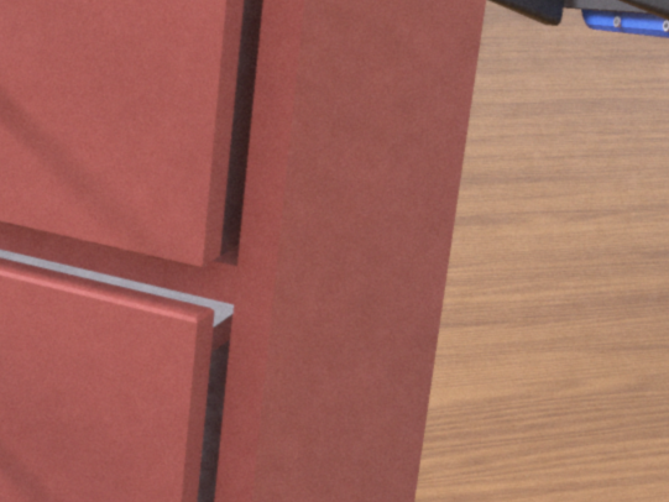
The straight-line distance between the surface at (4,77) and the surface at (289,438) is 13.8cm.
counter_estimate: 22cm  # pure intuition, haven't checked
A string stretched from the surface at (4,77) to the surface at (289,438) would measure 13.8cm.
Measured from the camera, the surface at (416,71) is 55.7cm away.
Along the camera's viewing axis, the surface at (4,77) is 46.9cm out.
